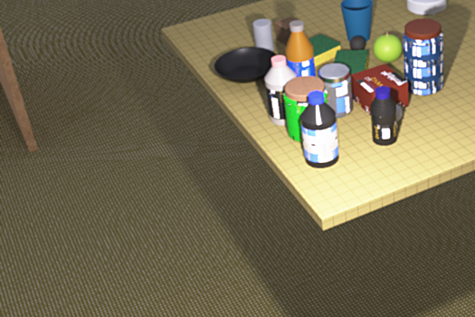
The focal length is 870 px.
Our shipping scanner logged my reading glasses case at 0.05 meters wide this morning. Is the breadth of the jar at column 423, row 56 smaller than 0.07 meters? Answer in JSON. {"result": false}
